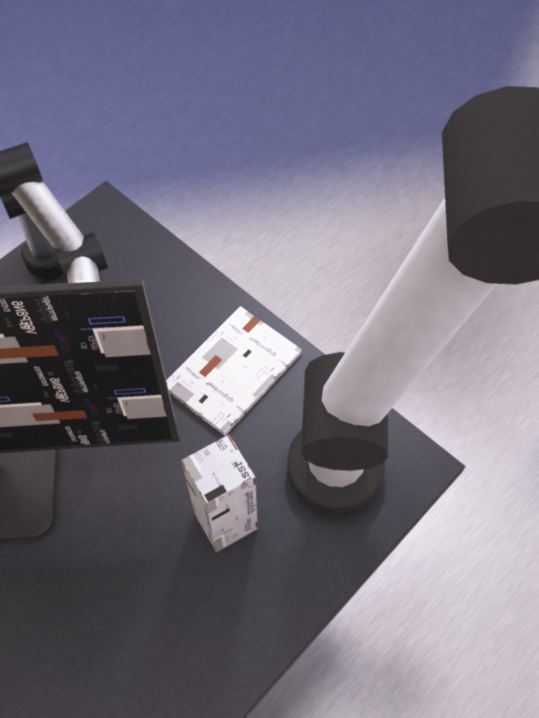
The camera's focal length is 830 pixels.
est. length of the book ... 19 cm
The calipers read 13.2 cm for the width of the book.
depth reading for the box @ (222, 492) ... 100.8 cm
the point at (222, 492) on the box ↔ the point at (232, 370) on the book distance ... 33.5 cm
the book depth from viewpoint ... 131 cm
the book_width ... 13.2 cm
